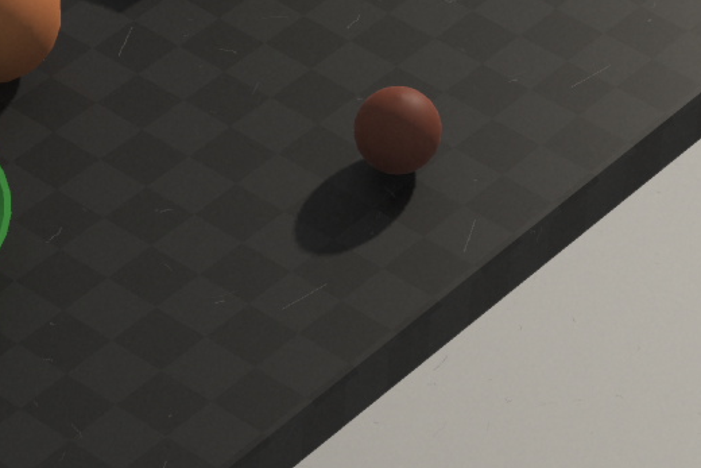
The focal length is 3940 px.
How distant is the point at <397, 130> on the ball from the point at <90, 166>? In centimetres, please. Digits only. 14
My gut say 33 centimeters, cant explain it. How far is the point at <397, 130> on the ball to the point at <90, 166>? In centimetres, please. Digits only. 14
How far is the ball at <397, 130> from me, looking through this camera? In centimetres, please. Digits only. 176
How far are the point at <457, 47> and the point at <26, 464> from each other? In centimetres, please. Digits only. 34
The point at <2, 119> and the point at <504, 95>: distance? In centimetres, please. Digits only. 23
